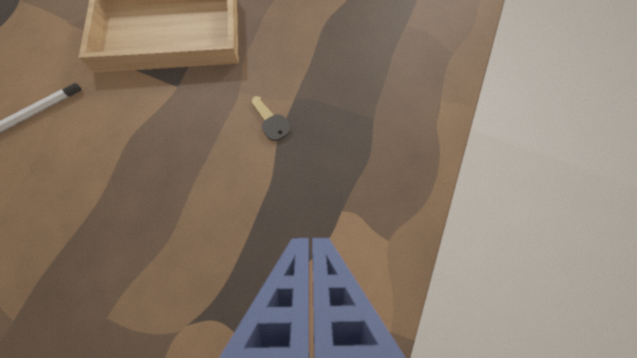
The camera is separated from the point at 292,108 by 260 mm.
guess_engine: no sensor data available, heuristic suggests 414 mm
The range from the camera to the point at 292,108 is 260 mm.
